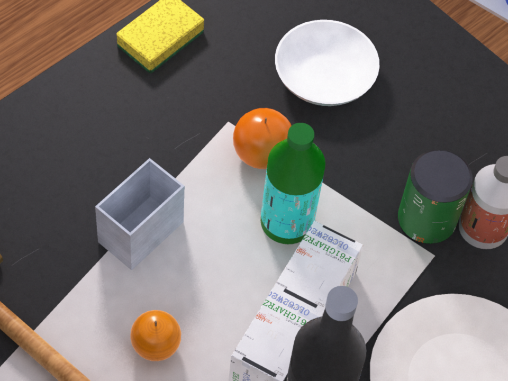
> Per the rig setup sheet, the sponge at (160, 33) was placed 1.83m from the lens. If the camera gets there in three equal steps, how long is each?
0.61m
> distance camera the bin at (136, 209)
Around 1.72m
